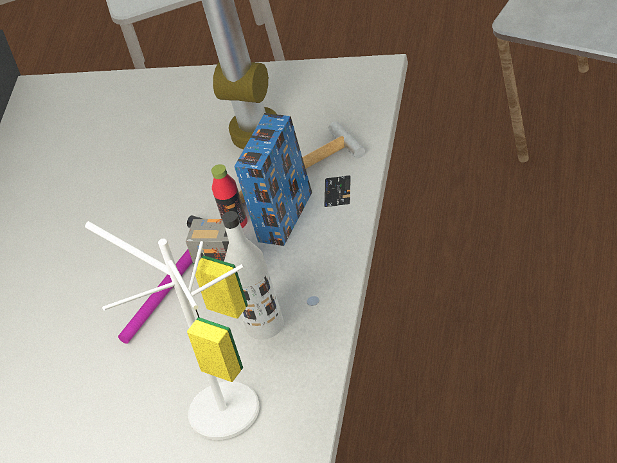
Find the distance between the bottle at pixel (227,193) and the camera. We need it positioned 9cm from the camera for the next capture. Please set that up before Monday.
405cm
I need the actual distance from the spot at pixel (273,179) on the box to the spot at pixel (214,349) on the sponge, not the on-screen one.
68cm
